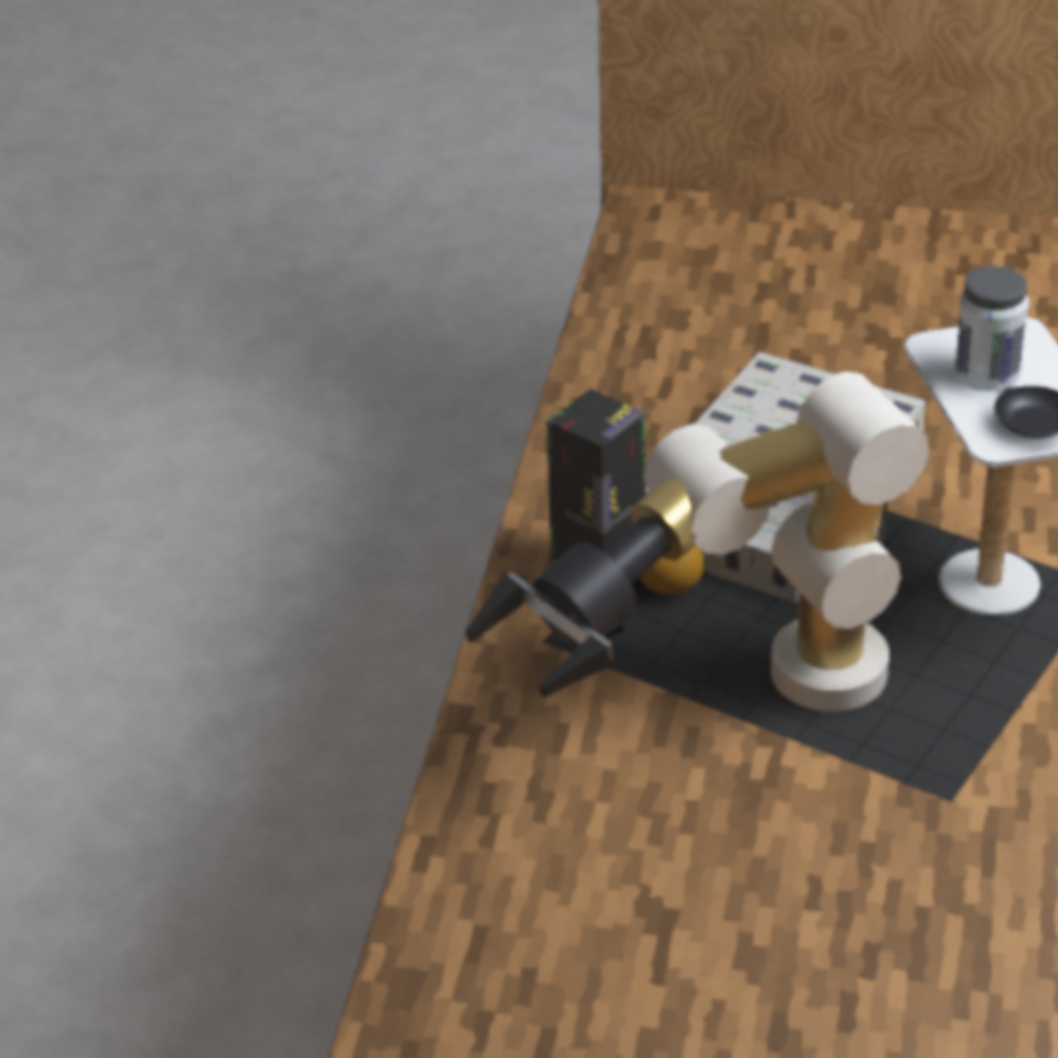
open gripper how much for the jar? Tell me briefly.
I'd put it at 0.06 meters.
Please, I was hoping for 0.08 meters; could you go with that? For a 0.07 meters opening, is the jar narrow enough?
Yes
